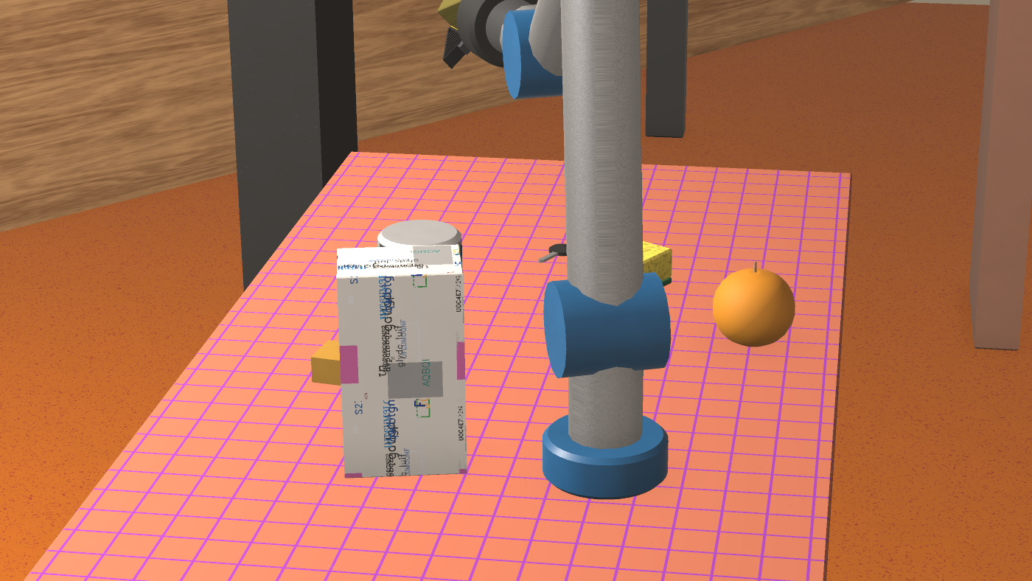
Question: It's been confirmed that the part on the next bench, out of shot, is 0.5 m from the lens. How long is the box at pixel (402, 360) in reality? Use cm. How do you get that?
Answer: Depth ≈ 170.5 cm
Edge pixels: (399, 246), (406, 474)
Apparent size = √((406 - 399)² + (474 - 246)²) = 228 px
Focal length ≈ 2190 px
Actual size = depth · apparent size / focal length = 170.5 · 228 / 2190 = 17.8 cm
